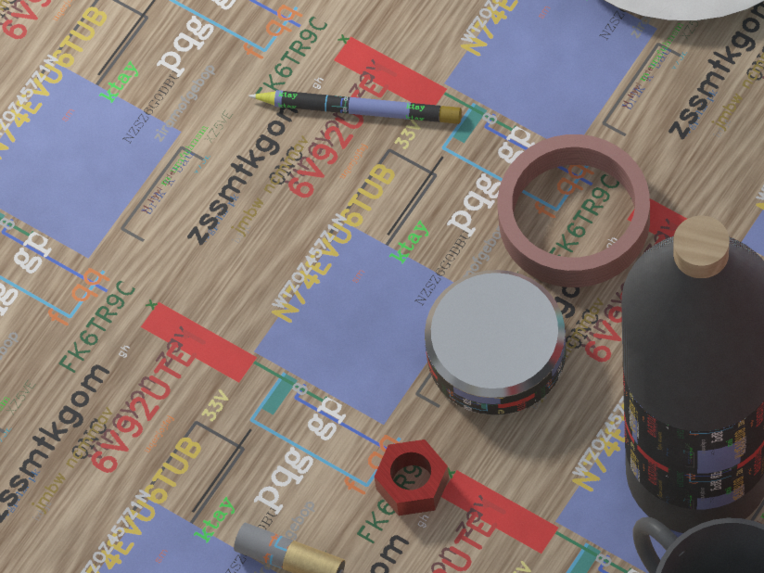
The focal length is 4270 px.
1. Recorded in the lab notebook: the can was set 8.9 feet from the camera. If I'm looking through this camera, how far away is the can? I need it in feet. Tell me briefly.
The distance from the camera to the can is 8.9 feet.
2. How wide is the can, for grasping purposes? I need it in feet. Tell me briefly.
The can has a width of 0.3 feet.
